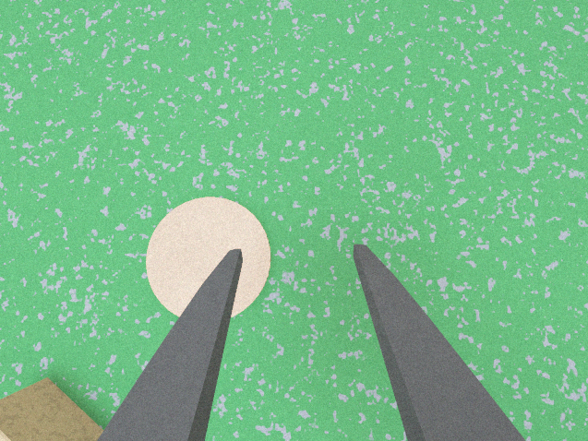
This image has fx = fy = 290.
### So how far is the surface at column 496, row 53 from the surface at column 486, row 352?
about 0.233 m

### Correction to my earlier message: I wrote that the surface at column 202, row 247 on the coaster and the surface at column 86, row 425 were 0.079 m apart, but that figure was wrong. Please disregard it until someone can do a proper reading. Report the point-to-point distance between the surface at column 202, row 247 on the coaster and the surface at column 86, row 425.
about 0.14 m

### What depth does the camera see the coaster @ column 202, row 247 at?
about 0.211 m

